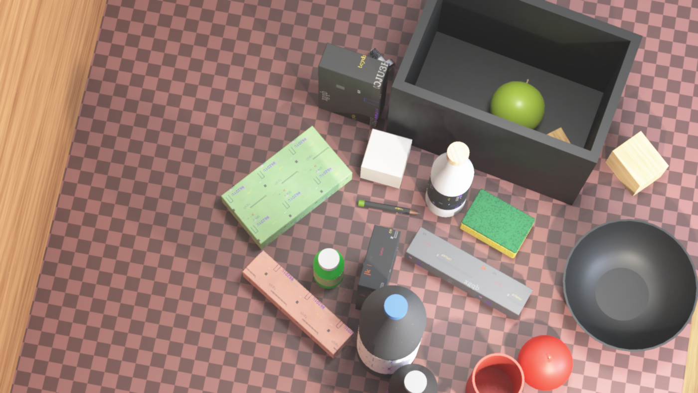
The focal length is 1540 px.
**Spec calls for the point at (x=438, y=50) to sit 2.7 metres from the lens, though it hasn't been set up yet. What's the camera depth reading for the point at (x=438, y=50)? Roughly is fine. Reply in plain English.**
That's 2.4 metres.

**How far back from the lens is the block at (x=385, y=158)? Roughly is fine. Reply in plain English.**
It's about 2.3 metres away.

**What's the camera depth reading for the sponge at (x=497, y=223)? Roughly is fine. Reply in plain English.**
Roughly 2.3 metres from the viewpoint.

